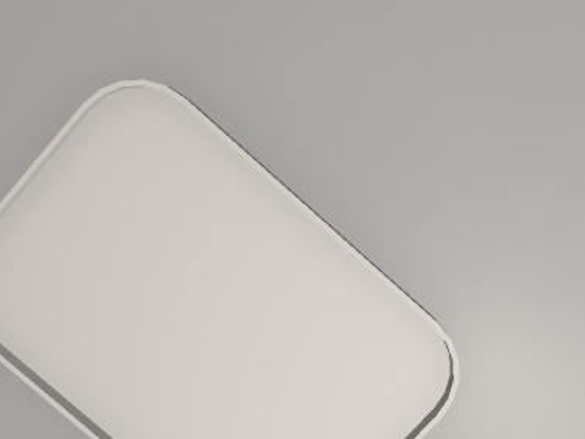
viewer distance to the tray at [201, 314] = 30 centimetres
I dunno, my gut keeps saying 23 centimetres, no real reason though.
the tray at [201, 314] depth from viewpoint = 30 centimetres
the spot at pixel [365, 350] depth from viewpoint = 30 centimetres
